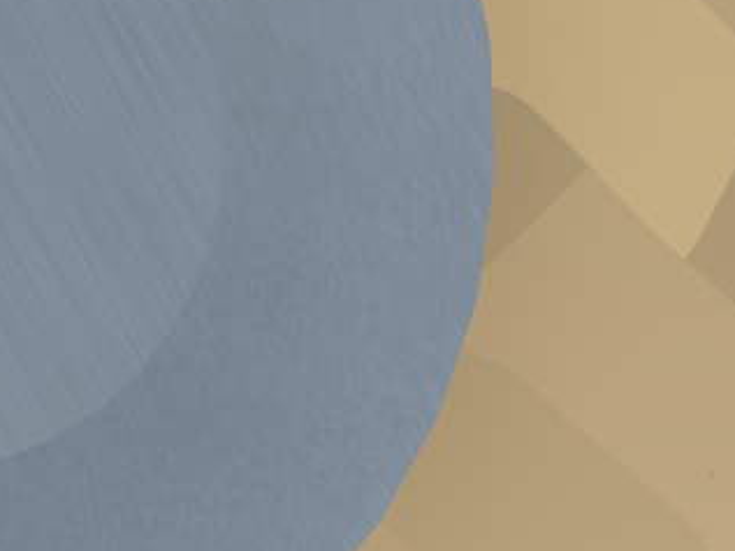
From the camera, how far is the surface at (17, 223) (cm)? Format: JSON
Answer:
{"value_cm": 19}
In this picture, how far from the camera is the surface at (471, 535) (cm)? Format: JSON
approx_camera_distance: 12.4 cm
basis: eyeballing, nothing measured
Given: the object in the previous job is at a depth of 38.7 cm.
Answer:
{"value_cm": 19.1}
